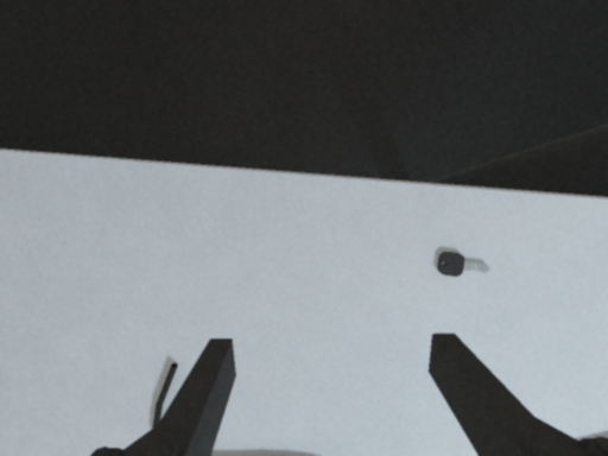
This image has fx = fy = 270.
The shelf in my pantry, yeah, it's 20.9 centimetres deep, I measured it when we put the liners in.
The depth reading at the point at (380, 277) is 22.6 centimetres.
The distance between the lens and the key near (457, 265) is 21.6 centimetres.
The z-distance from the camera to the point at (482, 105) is 107.1 centimetres.
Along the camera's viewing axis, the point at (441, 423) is 22.8 centimetres out.
